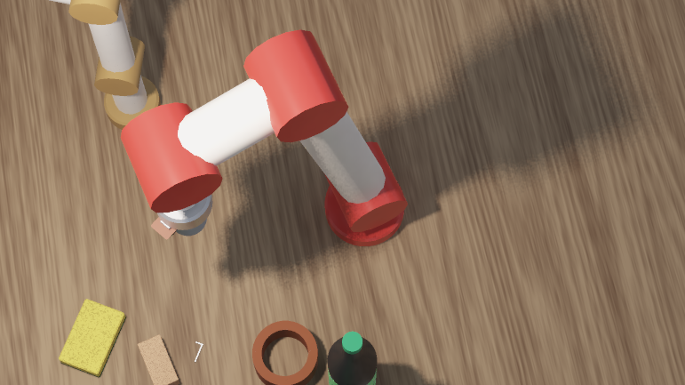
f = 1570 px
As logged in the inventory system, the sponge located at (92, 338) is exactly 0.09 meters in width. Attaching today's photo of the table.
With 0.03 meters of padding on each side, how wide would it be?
0.15 meters
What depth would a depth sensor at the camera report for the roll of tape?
3.12 meters
